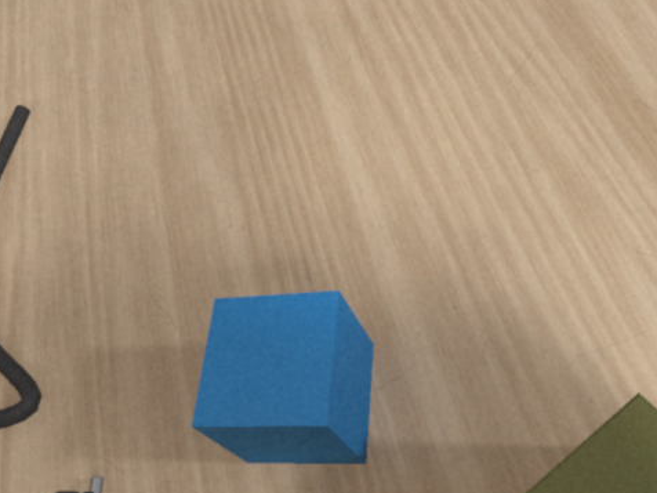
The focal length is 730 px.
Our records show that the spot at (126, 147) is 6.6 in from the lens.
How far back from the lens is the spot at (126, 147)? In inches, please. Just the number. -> 6.6
